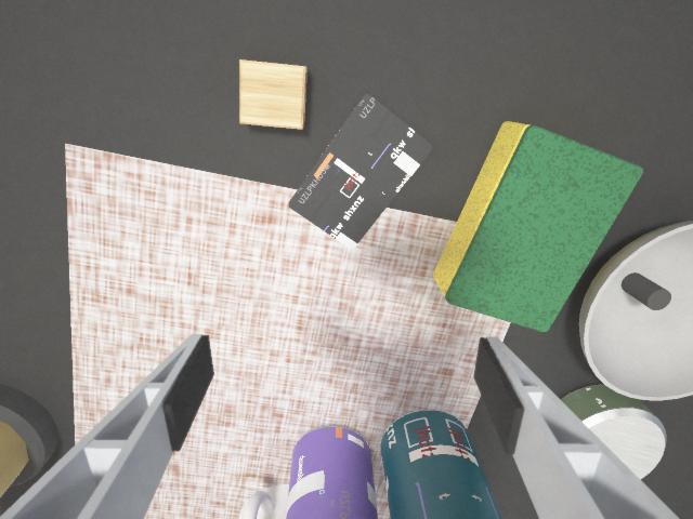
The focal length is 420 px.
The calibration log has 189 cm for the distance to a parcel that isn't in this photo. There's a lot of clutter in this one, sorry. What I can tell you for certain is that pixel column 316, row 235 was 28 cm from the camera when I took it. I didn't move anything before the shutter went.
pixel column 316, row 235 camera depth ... 28 cm
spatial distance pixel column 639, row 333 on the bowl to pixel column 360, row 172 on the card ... 24 cm
